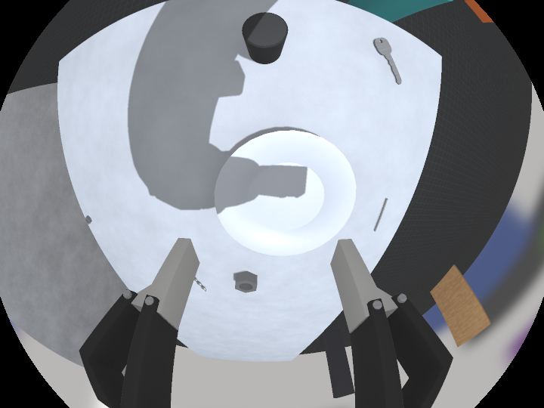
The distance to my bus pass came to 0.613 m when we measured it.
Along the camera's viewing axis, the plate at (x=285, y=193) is 0.18 m out.
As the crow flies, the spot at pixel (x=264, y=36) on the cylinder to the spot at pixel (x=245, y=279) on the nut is 0.264 m.
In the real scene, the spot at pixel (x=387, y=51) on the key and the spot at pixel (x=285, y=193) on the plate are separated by 0.186 m, point to point.
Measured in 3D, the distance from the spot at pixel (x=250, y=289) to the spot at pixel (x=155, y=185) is 0.195 m.
